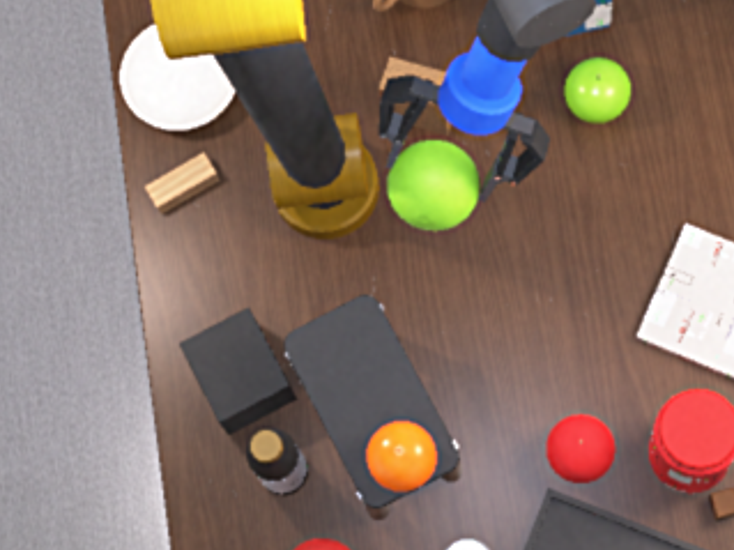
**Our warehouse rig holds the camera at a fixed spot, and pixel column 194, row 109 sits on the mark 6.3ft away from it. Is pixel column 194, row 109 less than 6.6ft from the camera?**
Yes

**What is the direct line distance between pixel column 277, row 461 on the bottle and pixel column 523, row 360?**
It comes to 0.9ft.

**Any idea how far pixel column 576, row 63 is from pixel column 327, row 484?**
I get 1.6ft.

